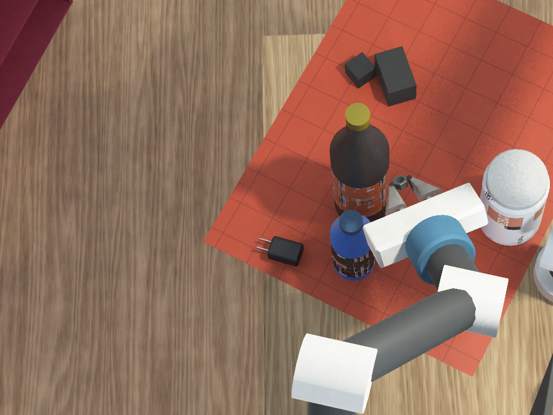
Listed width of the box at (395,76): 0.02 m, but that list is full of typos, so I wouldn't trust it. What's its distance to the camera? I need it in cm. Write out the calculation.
Actual size ≈ 4.6 cm
Edges: (379, 81), (411, 71)
Size in pixels = √((411 − 379)² + (81 − 71)²) = 34 px
Focal length ≈ 1560 px
Depth = focal length × actual size / size in pixels = 1560 × 4.6 / 34 = 211.1 cm
